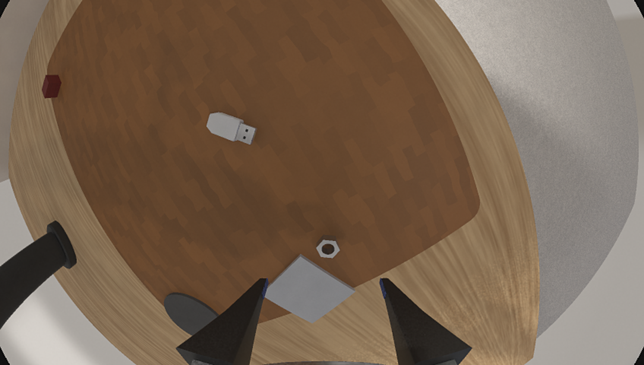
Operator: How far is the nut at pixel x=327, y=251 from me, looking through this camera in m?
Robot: 0.175 m
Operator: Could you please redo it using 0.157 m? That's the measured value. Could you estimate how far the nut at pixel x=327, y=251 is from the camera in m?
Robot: 0.157 m
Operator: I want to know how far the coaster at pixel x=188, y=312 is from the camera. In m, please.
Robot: 0.185 m
